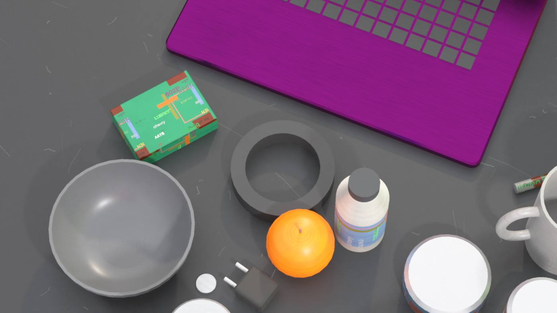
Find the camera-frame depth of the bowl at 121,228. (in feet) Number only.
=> 5
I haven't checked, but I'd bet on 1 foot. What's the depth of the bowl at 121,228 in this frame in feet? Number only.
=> 5
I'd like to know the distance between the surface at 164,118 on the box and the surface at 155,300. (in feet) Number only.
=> 0.6
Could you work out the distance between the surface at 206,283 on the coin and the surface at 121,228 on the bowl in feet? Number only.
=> 0.3
